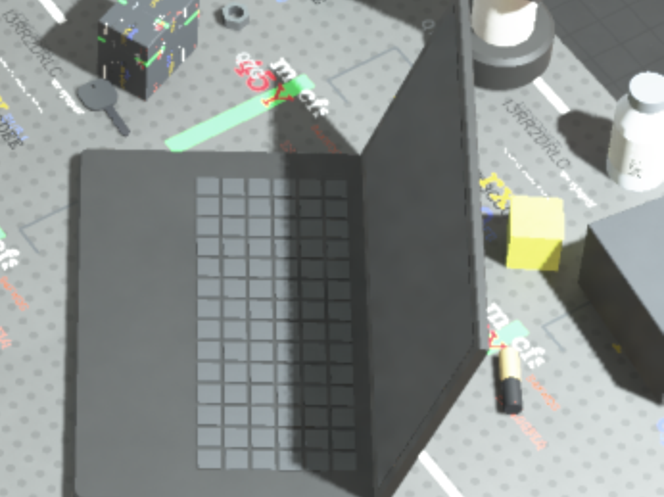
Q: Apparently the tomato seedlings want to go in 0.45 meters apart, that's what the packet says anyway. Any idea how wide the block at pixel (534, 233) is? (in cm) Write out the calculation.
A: Distance: about 302.8 cm
Edges: (507, 233), (561, 233)
Size in pixels = 561 - 507 = 54 px
Focal length: about 4160 px
True size = distance * size in pixels / focal length = 302.8 * 54 / 4160 = 3.9 cm
